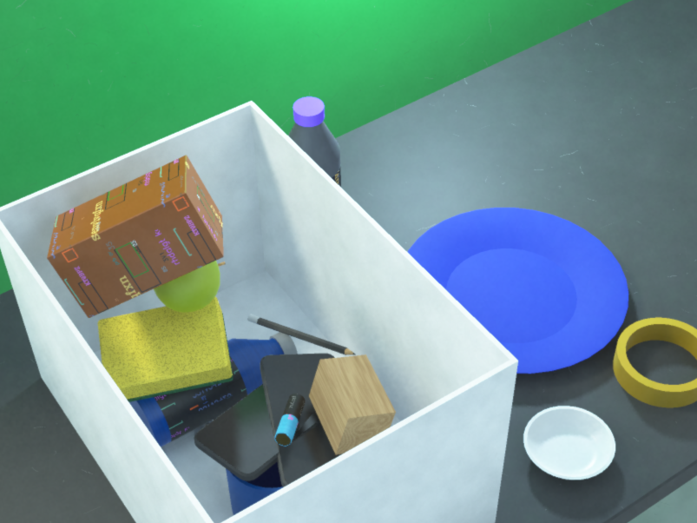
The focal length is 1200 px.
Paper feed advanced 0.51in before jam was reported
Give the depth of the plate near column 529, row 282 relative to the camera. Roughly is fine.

49in.

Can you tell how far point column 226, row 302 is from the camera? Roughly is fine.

48in.

